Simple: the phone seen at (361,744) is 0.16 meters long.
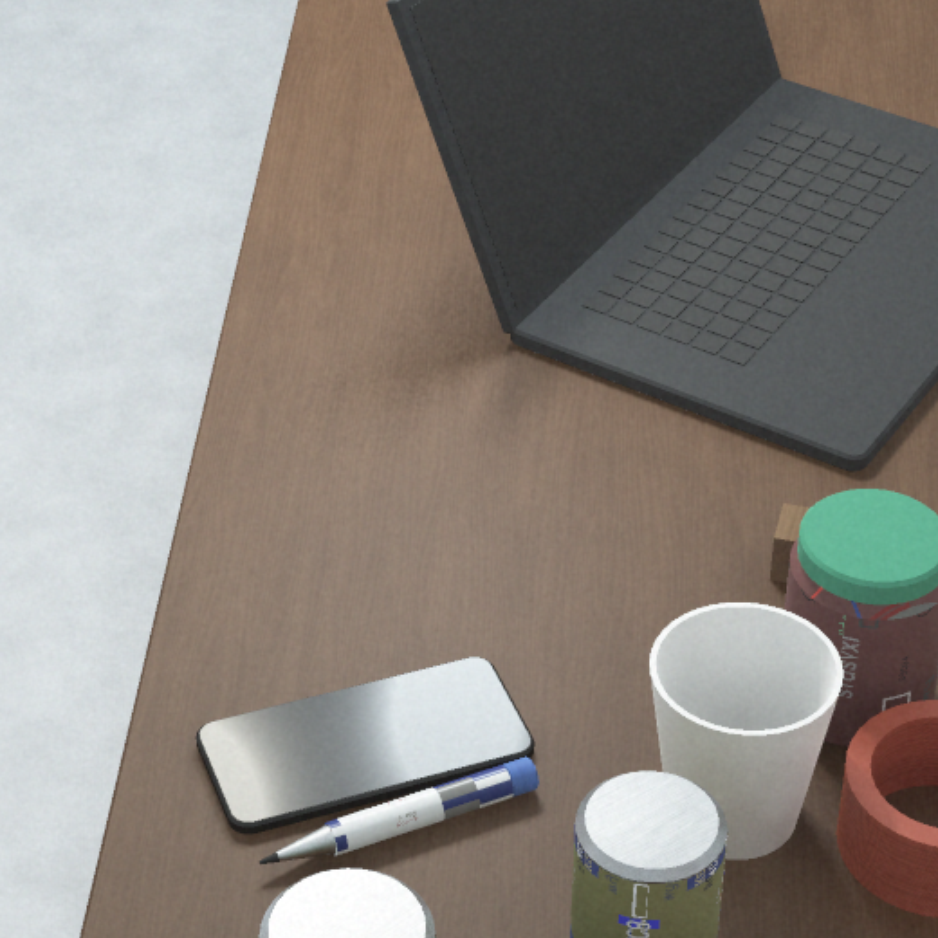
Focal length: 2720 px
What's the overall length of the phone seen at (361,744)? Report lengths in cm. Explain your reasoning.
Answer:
True span: about 16.0 cm (from the question)
Answer: 16.0 cm
